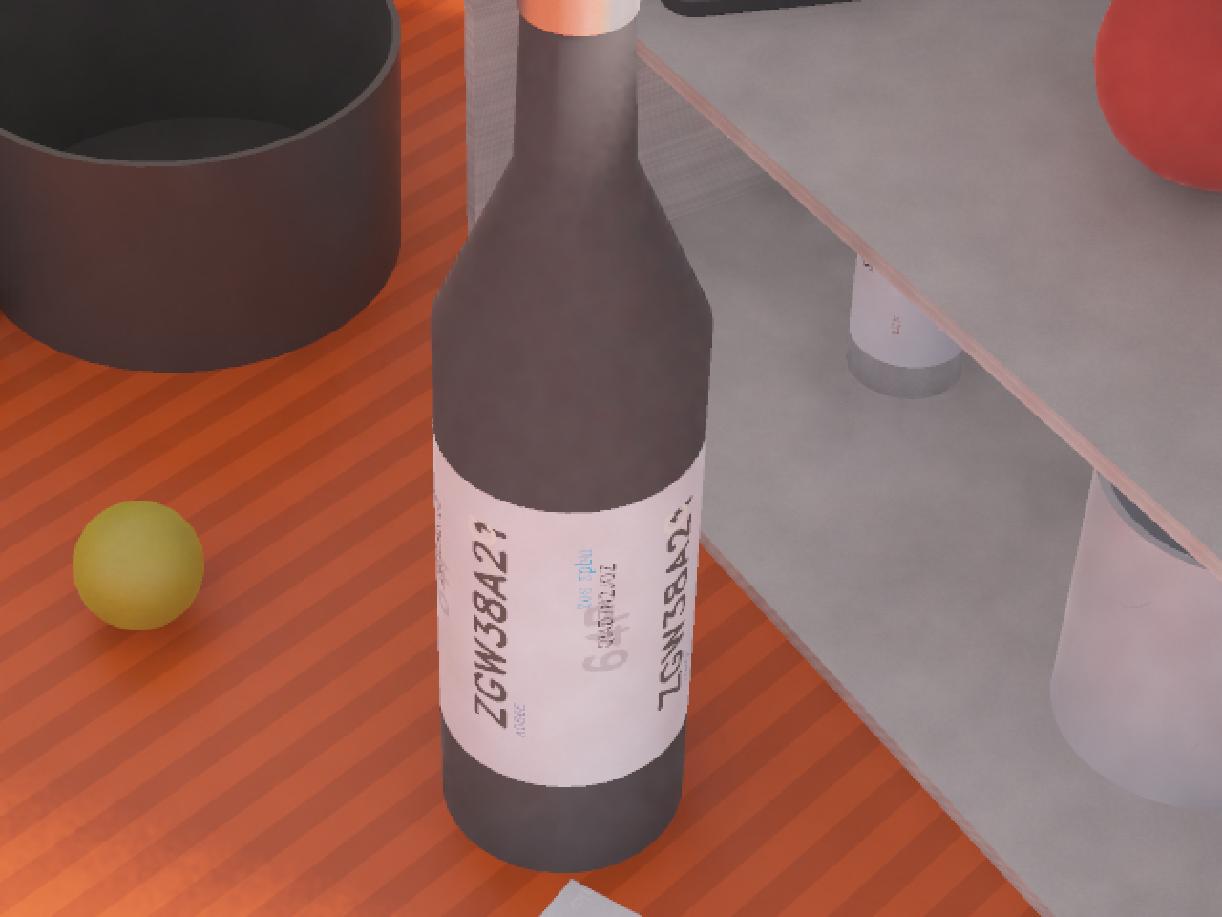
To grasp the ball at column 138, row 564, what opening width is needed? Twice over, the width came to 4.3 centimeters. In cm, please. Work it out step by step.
Real size ~ 4.3 cm (given)
There's nothing to calculate: the width is 4.3 cm.
